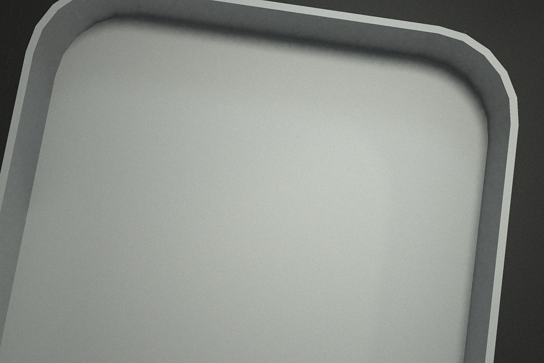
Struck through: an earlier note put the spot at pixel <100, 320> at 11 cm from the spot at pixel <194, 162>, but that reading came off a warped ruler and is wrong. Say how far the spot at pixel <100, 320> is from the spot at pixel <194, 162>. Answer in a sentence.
Going straight from the spot at pixel <100, 320> to the spot at pixel <194, 162> covers 7.6 cm.
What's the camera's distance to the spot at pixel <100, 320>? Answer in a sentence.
Along the camera's viewing axis, the spot at pixel <100, 320> is 31.8 cm out.
